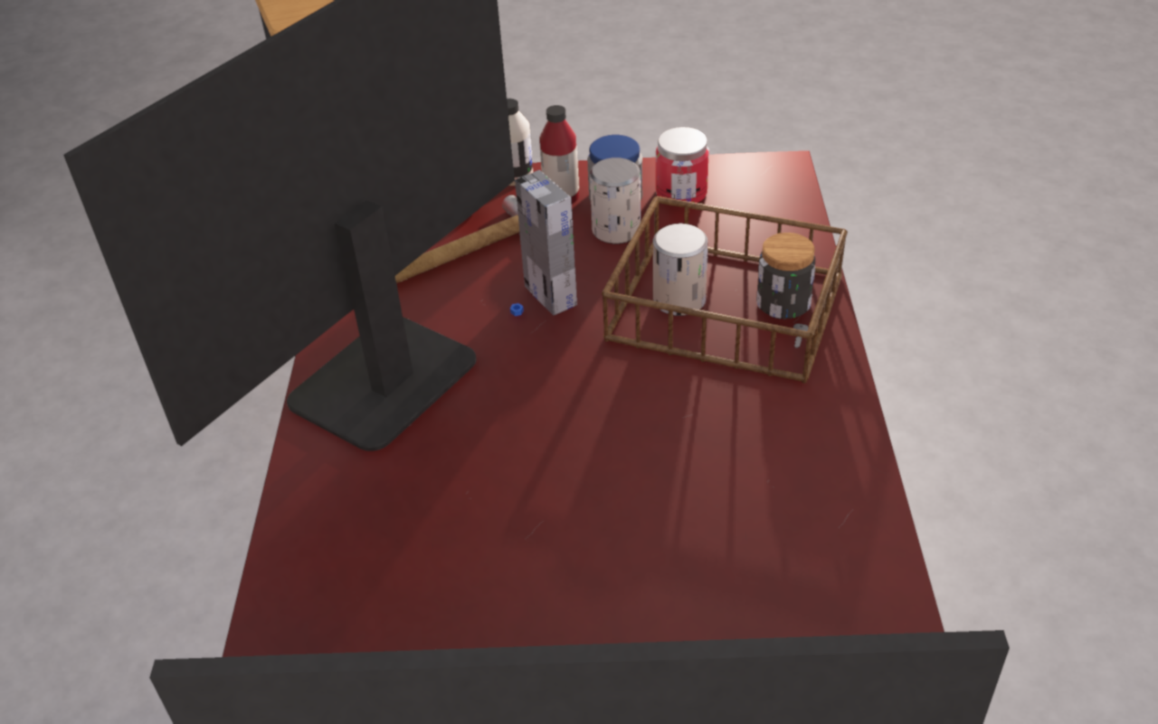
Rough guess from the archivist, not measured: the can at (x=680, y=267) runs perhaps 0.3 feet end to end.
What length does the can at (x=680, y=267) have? about 0.4 feet
